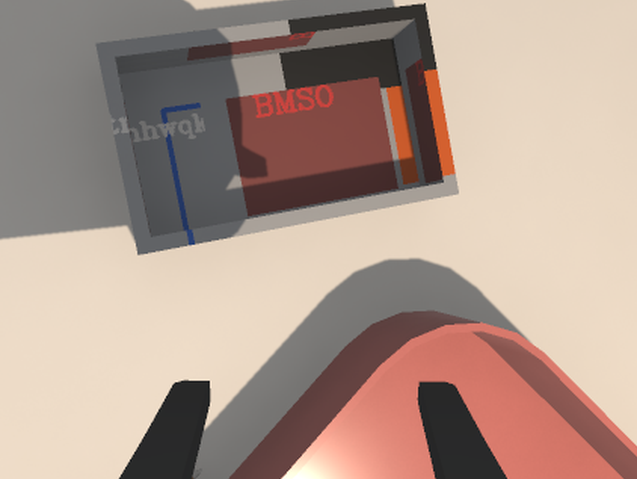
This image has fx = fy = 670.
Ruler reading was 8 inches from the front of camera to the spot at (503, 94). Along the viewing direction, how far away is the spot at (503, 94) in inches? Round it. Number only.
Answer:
8
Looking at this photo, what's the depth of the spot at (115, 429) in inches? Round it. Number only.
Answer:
7
